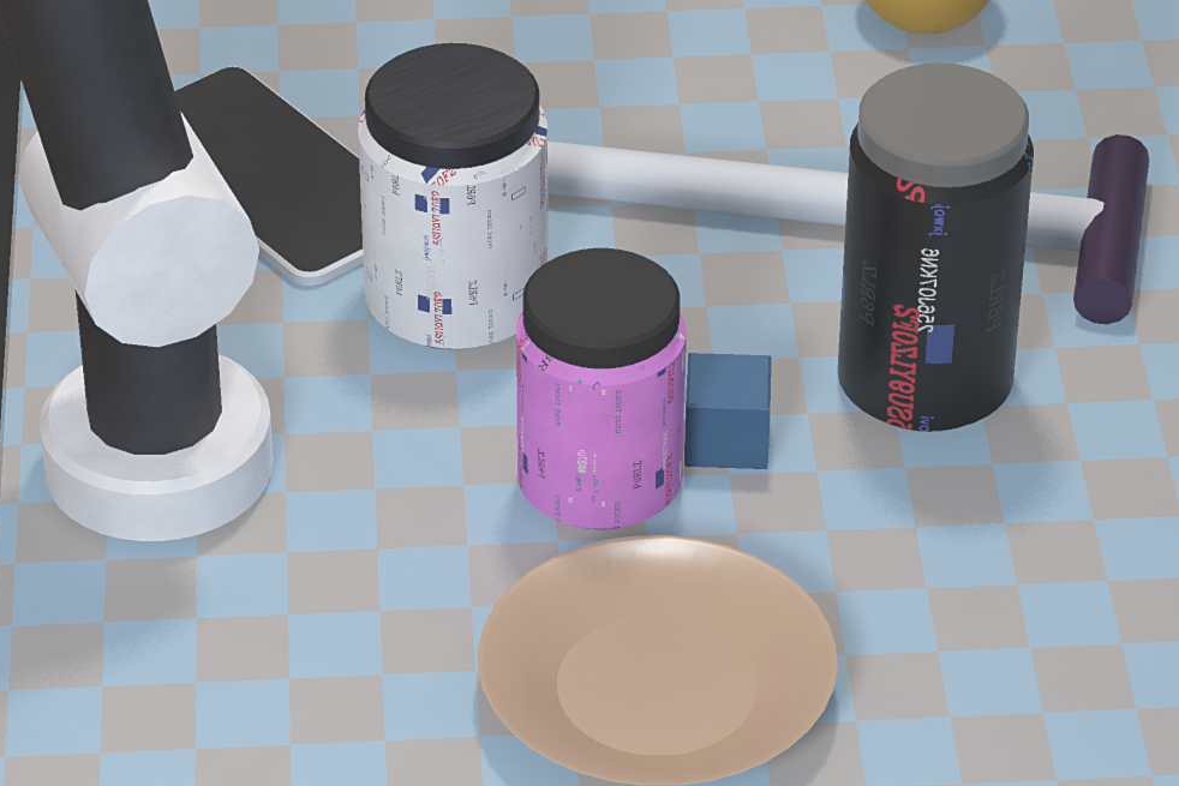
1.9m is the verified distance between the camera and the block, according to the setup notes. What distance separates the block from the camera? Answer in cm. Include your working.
Depth ≈ 190.0 cm (given)
There's nothing to calculate: the depth is 190.0 cm.
